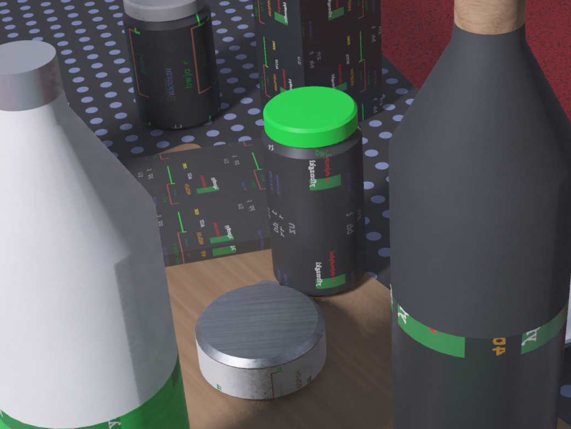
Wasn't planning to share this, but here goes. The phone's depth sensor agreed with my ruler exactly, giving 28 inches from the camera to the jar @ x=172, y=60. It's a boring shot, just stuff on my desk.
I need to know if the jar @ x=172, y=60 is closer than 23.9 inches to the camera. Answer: no
